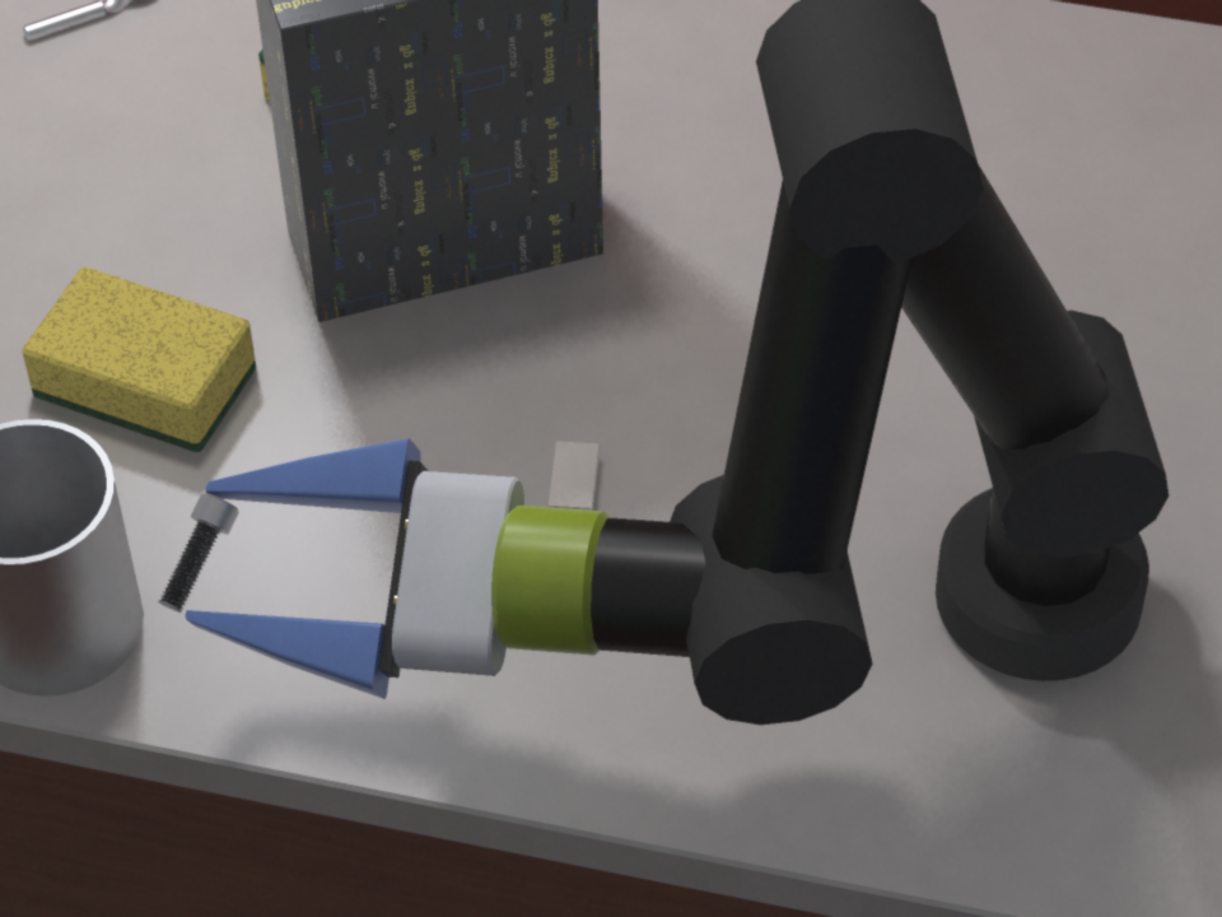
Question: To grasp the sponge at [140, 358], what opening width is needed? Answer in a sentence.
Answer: It measures about 0.07 metres.

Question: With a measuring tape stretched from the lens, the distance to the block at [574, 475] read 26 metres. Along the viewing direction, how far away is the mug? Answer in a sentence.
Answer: I'd estimate 1.38 metres.

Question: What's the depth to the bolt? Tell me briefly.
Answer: Roughly 1.35 metres from the viewpoint.

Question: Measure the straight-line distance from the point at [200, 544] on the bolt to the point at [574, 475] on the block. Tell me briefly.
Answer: Estimated: 0.22 metres.

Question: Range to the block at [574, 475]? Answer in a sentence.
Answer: About 1.5 metres, going by the photo. Is 26 metres a typo?

